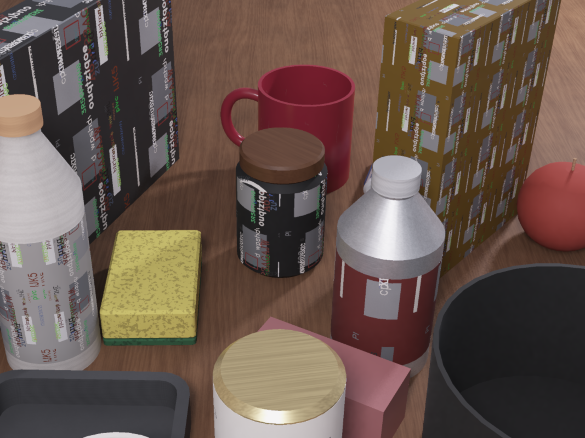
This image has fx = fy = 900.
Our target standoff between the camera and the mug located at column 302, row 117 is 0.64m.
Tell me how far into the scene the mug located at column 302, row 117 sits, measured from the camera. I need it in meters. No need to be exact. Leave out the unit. 0.76
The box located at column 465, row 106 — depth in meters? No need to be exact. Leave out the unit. 0.62
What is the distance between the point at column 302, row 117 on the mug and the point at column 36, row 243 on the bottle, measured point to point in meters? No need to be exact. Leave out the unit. 0.29
